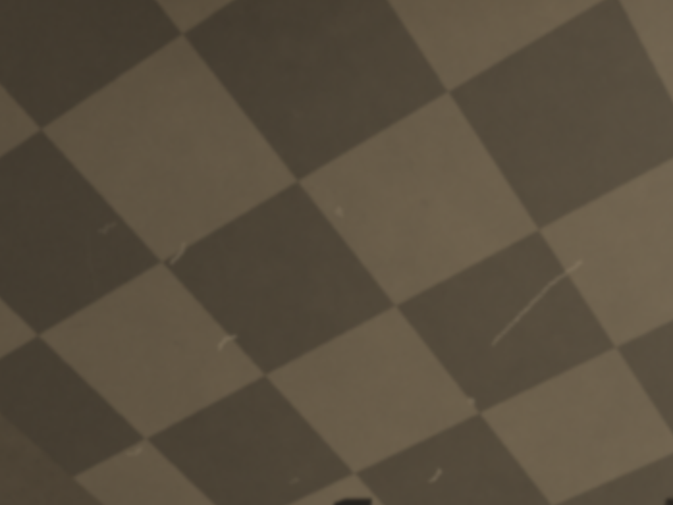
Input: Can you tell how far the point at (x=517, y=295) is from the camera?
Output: I'd estimate 186 mm.
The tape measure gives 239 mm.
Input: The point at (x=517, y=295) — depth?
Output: The answer is 239 mm.
